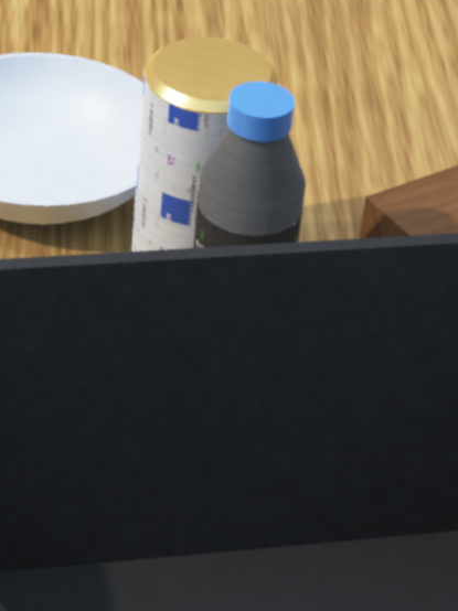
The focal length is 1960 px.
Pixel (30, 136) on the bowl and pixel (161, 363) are 13.6 in apart.
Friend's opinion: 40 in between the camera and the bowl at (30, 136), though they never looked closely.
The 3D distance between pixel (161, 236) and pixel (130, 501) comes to 7.5 in.
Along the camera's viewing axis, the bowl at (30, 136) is 43.5 in out.
